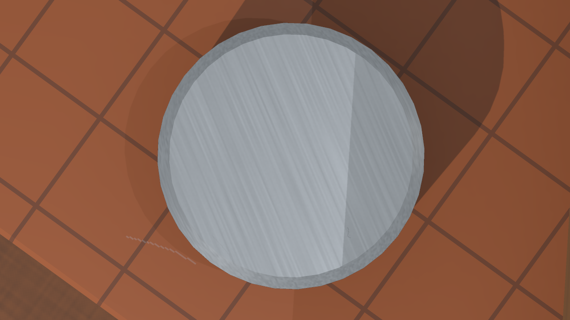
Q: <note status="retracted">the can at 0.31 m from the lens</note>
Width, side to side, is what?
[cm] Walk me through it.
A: Distance ≈ 54.3 cm
Edge pixels: (161, 128), (421, 183)
Size in the image = √((421 - 161)² + (183 - 128)²) = 266 px
Focal length ≈ 1710 px
True size = distance × size in the image / focal length = 54.3 × 266 / 1710 = 8.4 cm
